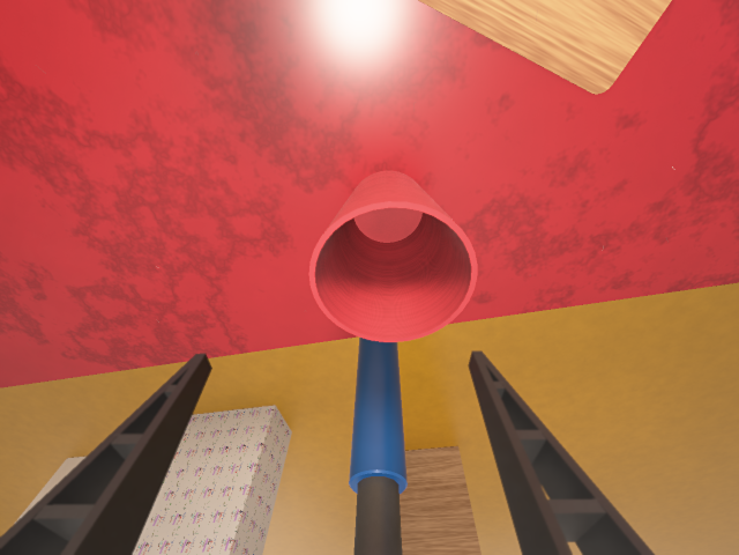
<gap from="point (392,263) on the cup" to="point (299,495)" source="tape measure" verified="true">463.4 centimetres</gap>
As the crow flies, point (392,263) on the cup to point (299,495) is 463.4 centimetres.
